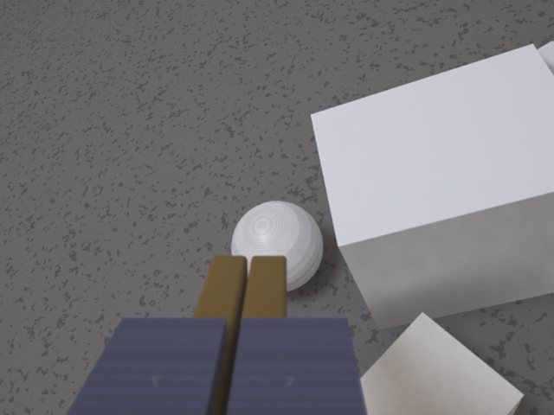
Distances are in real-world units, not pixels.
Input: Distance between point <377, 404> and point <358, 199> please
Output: roughly 3 inches
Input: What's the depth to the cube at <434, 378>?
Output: roughly 6.7 inches
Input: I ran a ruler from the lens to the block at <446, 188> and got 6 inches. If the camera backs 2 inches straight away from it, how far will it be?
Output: 8 inches
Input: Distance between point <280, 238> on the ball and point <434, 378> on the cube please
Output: roughly 3.5 inches
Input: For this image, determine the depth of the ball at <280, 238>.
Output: roughly 8.7 inches
